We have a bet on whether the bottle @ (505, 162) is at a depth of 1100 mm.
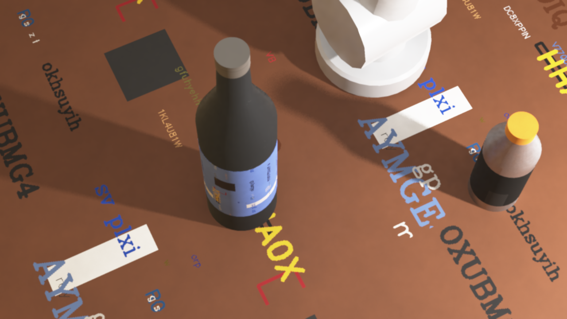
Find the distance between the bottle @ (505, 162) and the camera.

It's about 1018 mm away.

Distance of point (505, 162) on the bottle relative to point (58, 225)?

474 mm or so.

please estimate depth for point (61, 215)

Maybe 1108 mm.

